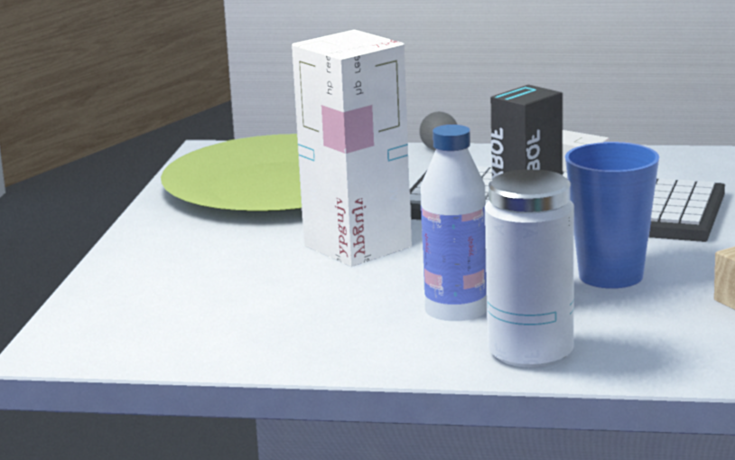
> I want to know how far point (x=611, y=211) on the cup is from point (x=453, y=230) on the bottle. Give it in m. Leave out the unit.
0.14
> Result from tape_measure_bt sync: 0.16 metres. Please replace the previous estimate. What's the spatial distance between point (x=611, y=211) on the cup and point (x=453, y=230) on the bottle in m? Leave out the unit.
0.16
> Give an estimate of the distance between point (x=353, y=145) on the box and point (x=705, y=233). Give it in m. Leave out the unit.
0.37
